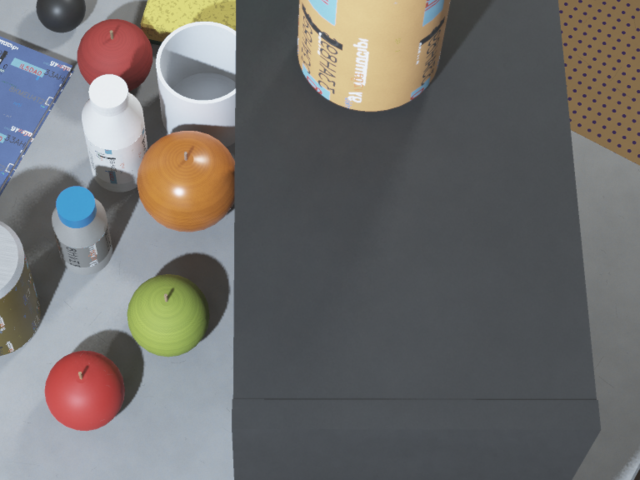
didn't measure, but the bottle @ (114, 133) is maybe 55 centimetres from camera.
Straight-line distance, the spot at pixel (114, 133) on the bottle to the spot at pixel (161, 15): 16.7 centimetres.
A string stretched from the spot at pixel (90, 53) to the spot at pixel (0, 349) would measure 25.9 centimetres.
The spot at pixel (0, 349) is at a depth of 126.9 centimetres.
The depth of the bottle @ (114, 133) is 126.7 centimetres.
